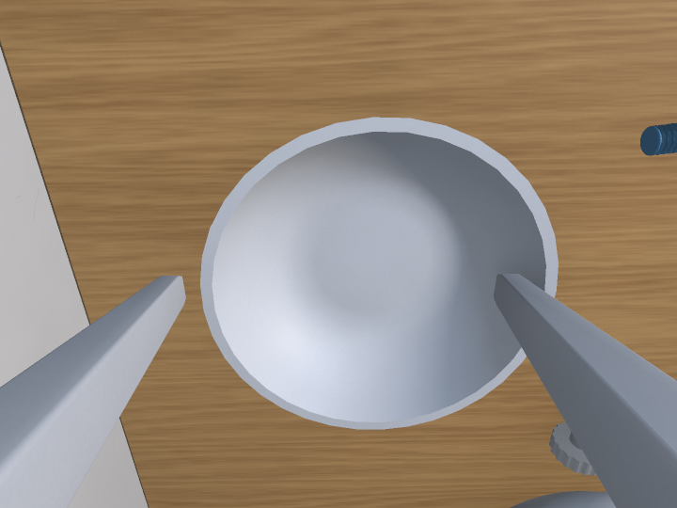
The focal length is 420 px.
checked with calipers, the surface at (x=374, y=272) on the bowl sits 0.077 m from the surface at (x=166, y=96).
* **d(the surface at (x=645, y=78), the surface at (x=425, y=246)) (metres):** 0.072
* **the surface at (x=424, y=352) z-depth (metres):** 0.136
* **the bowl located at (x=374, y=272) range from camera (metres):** 0.131
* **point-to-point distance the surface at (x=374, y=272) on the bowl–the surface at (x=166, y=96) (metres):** 0.077
